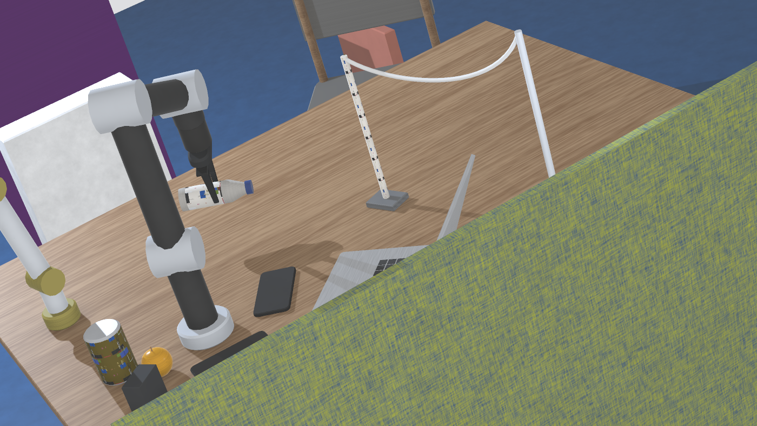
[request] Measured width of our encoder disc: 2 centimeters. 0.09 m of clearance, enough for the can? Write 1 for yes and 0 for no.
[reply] 1
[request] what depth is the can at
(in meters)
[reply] 2.74 m
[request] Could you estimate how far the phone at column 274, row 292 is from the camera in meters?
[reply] 2.9 m
